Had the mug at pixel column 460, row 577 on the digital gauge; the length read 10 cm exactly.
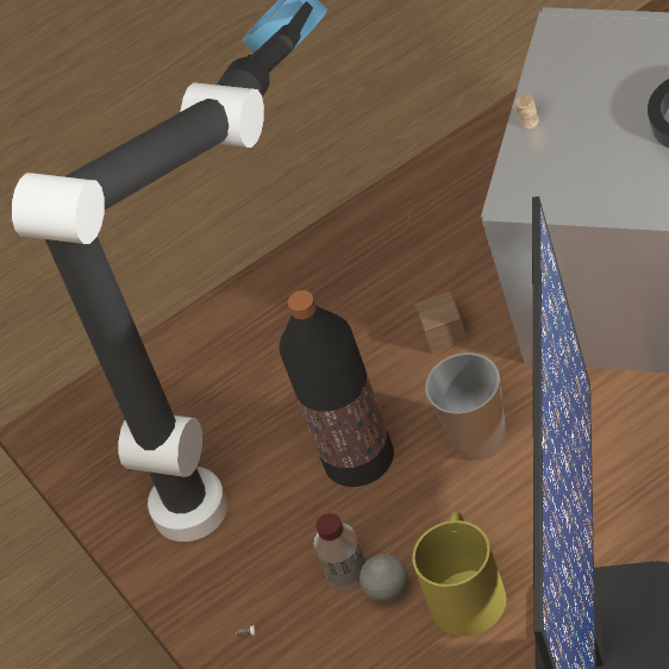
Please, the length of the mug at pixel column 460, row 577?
I'll go with the given 10 cm.
